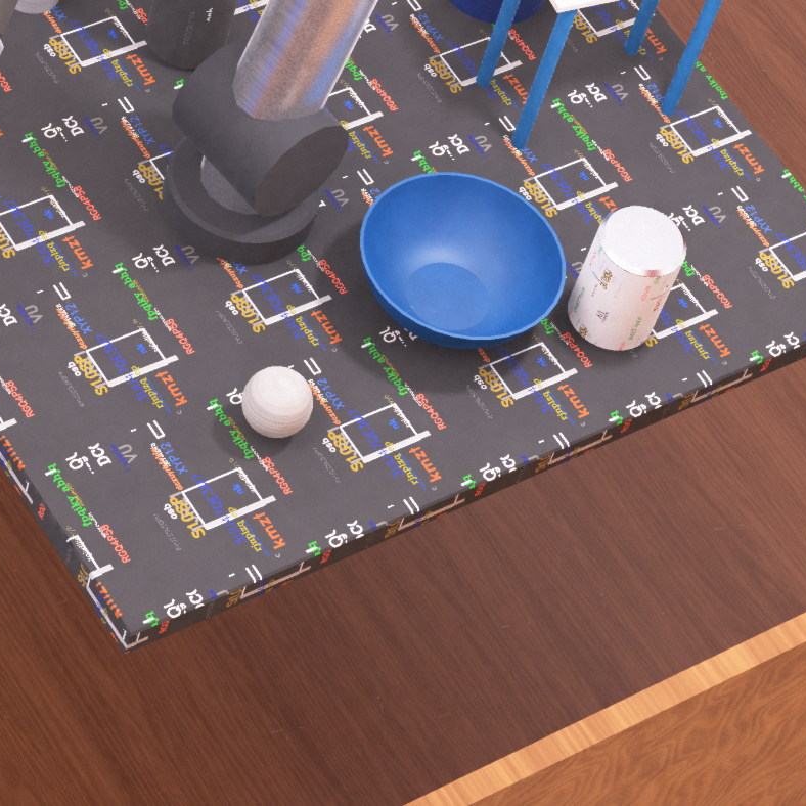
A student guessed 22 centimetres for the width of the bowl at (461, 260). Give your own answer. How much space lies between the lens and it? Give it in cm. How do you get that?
Actual size ≈ 16.7 cm
Endpoints: (362, 260), (564, 260)
Size in the image = 564 - 362 = 202 px
Focal length ≈ 3430 px
Depth = focal length * actual size / size in the image = 3430 * 16.7 / 202 = 283.6 cm
